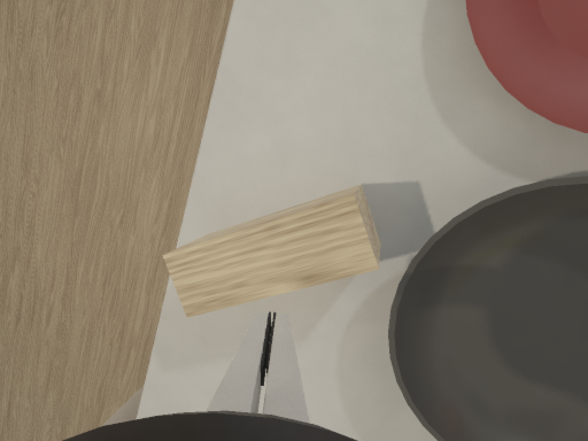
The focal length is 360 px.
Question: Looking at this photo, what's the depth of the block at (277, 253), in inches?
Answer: about 6.6 in

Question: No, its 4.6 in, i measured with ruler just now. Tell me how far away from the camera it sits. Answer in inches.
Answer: 4.6 in

